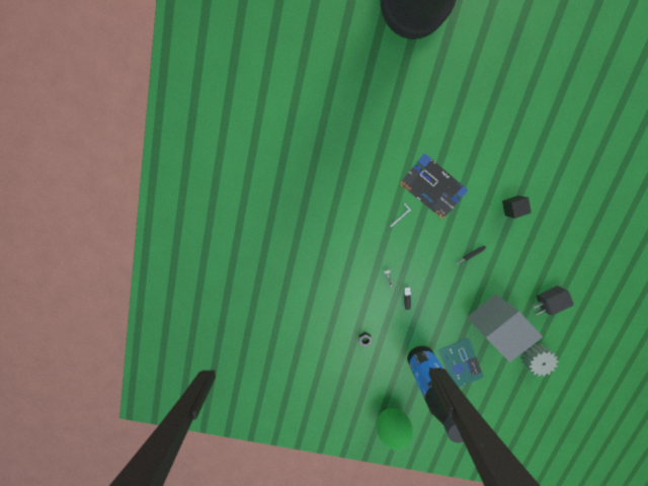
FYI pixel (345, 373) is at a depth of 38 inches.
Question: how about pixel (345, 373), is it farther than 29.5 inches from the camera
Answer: Yes

